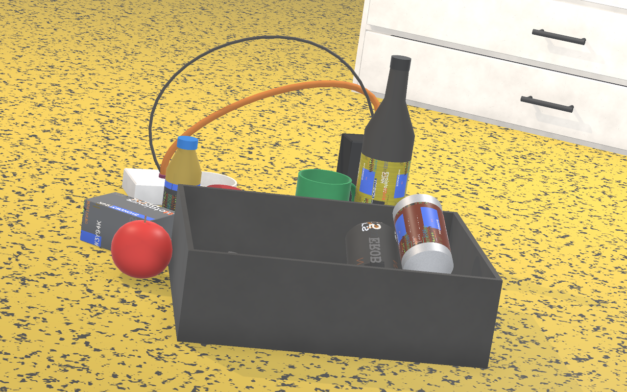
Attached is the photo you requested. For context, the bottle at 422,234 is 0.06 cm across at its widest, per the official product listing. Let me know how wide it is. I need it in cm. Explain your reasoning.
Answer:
0.06 cm can't be right, so I'll go by the picture.
Distance from the camera ≈ 233.6 cm
Edges: (397, 240), (446, 231)
Span in pixels = sqrt((446 - 397)^2 + (240 - 231)^2) = 50 px
Focal length ≈ 1790 px
Real span = distance from the camera * span in pixels / focal length = 233.6 * 50 / 1790 = 6.5 cm
